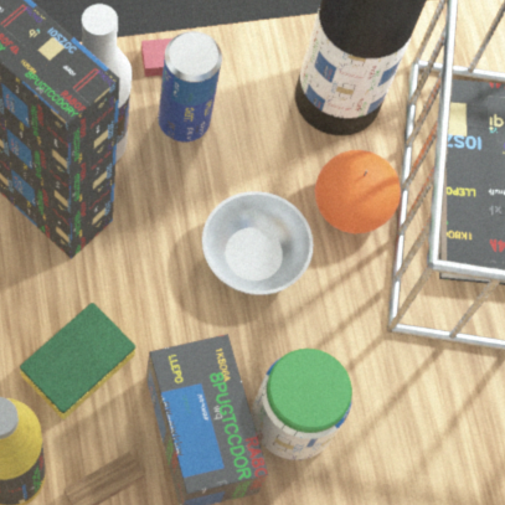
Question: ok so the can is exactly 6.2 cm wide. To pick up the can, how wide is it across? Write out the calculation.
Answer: Real size = 6.2 cm (from the question)
So the width is 6.2 cm.
